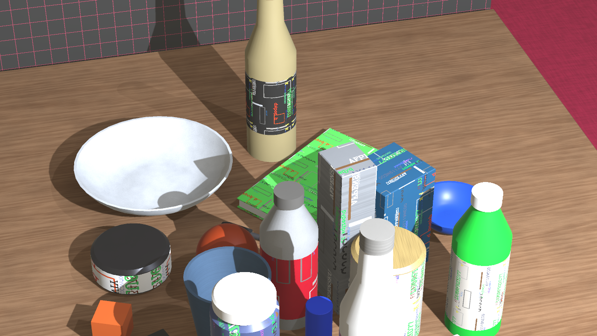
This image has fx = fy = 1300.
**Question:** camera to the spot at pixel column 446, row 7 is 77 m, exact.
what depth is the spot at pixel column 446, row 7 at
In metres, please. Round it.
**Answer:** About 1.89 m, going by the photo. Is 77 m a typo?

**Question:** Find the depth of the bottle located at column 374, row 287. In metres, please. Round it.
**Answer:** 1.12 m

